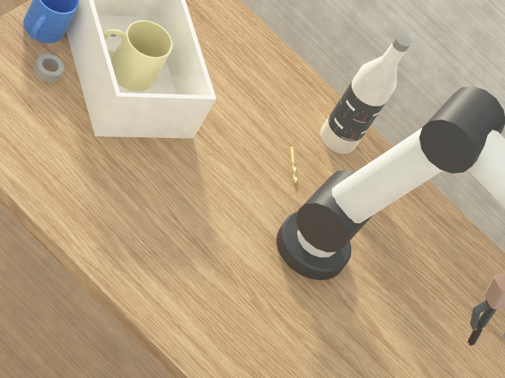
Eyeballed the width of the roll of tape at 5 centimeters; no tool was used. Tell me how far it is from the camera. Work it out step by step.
Real size ≈ 5.2 cm
Edge pixels: (36, 61), (61, 74)
Apparent size = √((61 − 36)² + (74 − 61)²) = 28 px
Focal length ≈ 2350 px
Distance = focal length × real size / apparent size = 2350 × 5.2 / 28 = 436.4 cm
